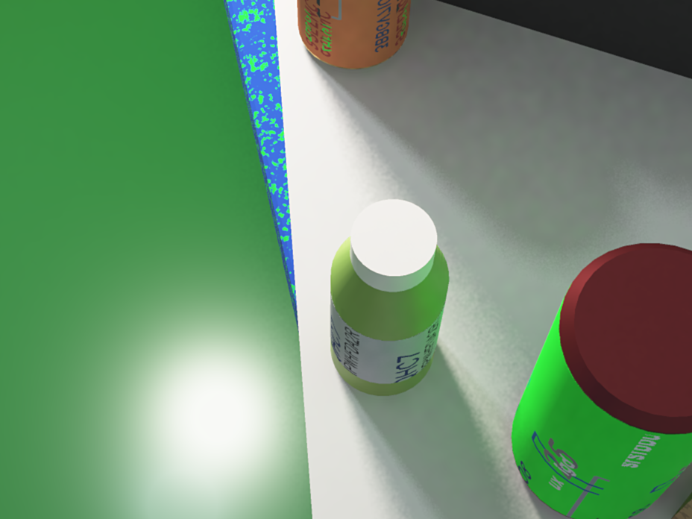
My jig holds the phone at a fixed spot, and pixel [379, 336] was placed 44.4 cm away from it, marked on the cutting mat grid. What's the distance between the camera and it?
44.4 cm
